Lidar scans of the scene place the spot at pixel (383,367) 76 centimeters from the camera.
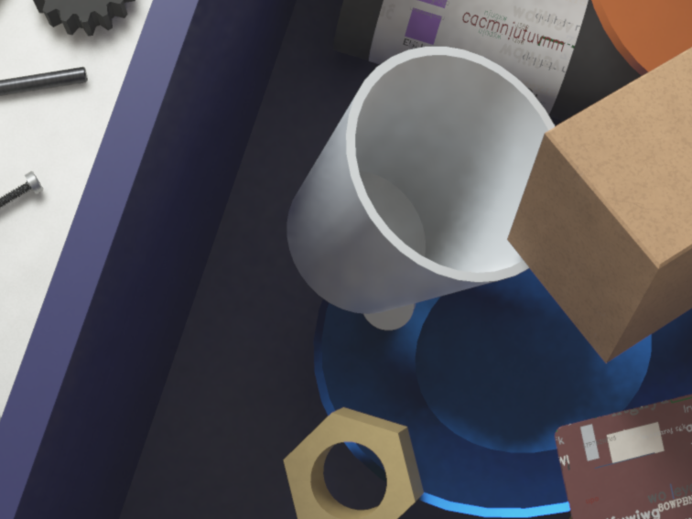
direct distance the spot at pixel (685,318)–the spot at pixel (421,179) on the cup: 13.8 centimeters
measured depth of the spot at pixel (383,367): 76 centimeters
